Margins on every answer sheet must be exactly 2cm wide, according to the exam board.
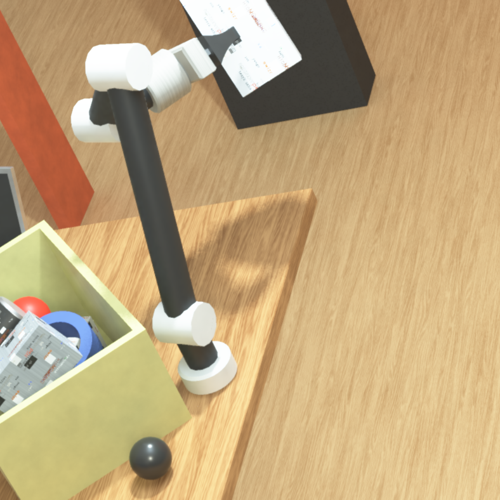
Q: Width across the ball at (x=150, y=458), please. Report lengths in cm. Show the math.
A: Distance from the camera ≈ 237.0 cm
Edge pixels: (129, 458), (171, 458)
Size in pixels = 171 - 129 = 42 px
Focal length ≈ 1780 px
Real size = distance from the camera * size in pixels / focal length = 237.0 * 42 / 1780 = 5.6 cm
